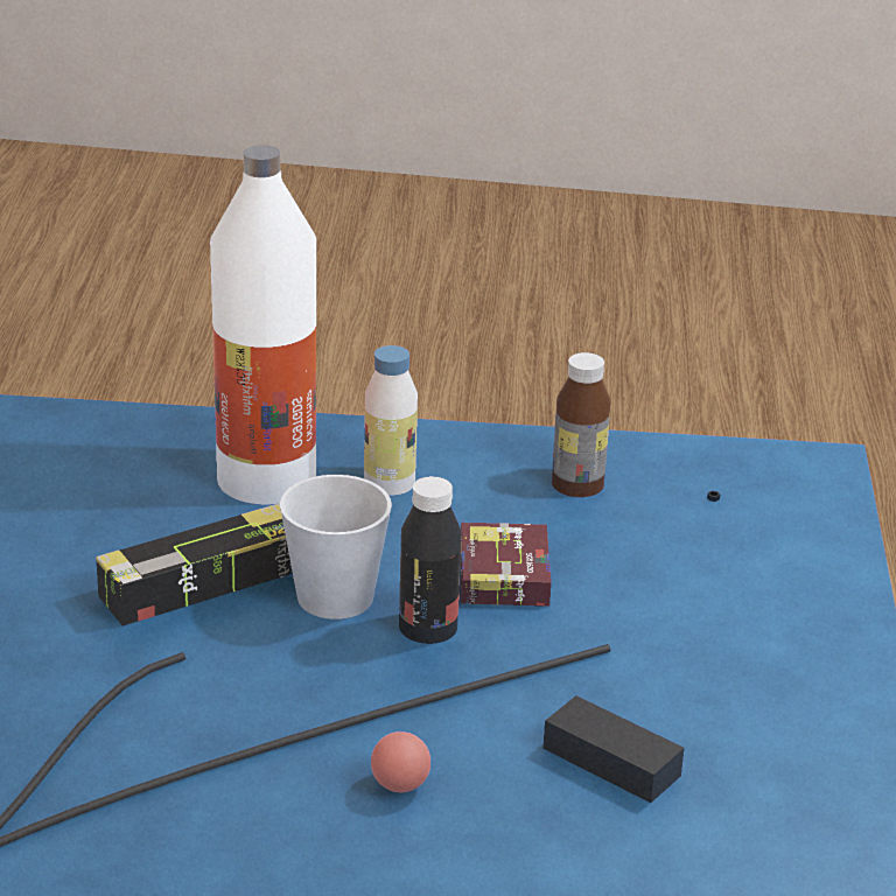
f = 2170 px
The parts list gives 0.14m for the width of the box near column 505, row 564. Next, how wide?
0.14m
